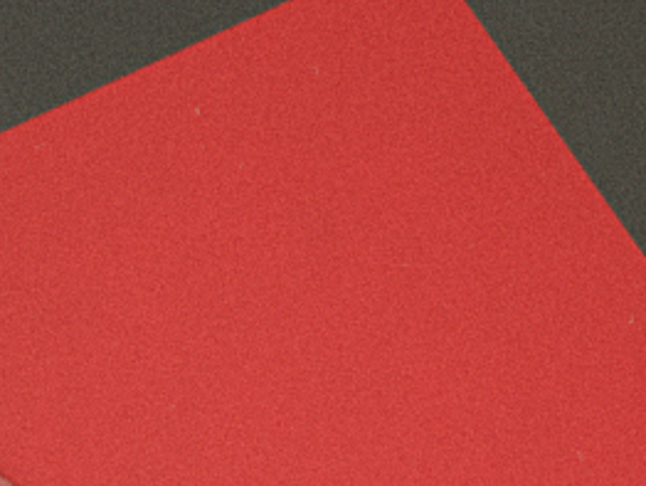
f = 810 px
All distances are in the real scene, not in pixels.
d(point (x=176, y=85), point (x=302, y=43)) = 7.4 centimeters
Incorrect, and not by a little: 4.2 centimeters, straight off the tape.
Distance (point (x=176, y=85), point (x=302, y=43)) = 4.2 centimeters
